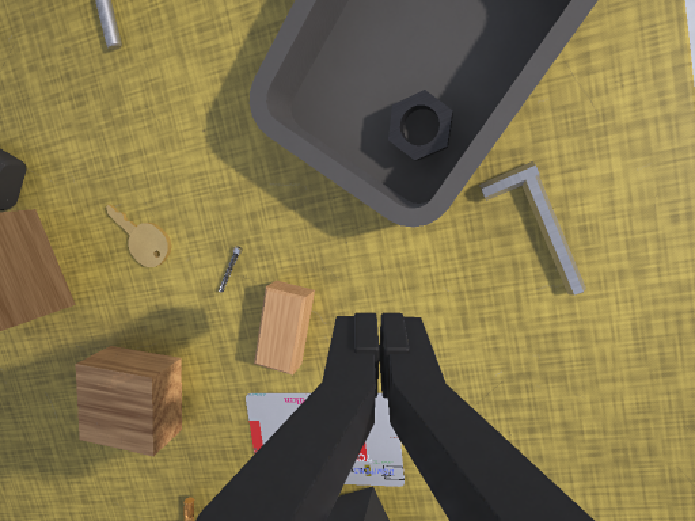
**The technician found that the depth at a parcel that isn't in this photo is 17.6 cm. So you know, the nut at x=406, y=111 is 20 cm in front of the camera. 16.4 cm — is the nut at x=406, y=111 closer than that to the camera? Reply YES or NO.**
NO

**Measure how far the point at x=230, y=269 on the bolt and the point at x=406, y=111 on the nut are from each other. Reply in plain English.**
Taking depth into account, the point at x=230, y=269 on the bolt and the point at x=406, y=111 on the nut are 12 cm apart.

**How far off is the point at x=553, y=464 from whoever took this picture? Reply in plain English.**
The distance between the lens and the point at x=553, y=464 is 22.9 cm.

